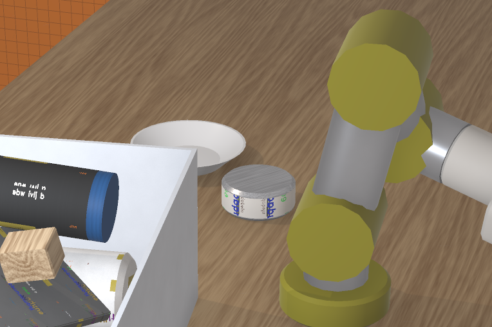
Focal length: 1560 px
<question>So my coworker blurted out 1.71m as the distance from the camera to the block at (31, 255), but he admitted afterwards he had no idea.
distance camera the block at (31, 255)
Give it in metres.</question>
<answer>1.41m</answer>
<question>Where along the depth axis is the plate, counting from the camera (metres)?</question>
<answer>1.95m</answer>
